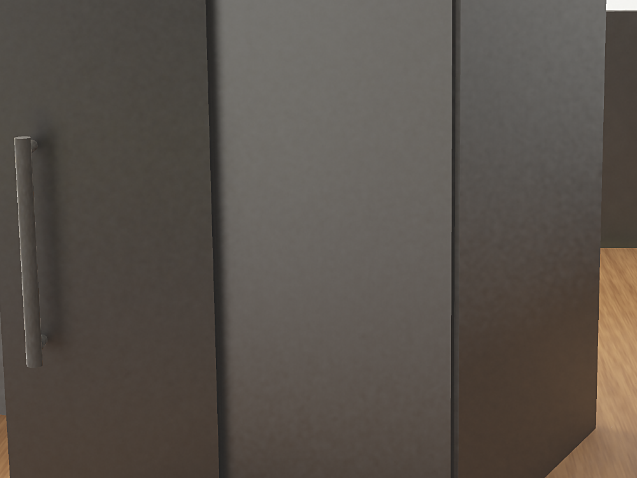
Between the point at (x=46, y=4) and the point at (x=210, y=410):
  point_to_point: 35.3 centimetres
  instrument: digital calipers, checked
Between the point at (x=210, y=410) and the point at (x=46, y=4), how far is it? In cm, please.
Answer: 35.3 centimetres
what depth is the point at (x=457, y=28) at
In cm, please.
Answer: ~117 centimetres
